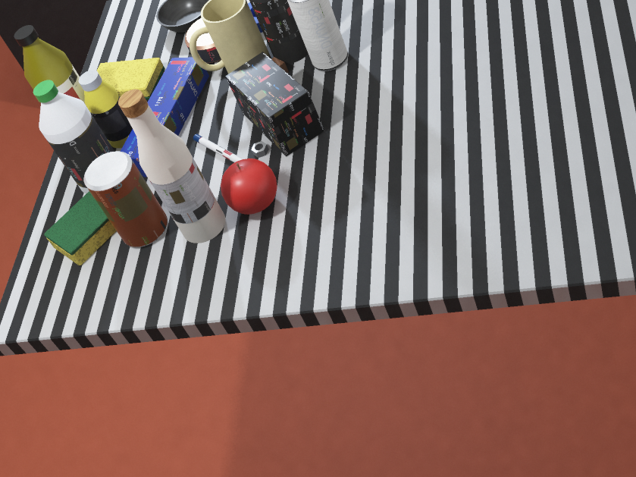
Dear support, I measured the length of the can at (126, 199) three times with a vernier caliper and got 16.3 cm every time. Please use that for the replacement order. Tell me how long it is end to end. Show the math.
Physical size = 16.3 cm (your figure)
Answer: 16.3 cm
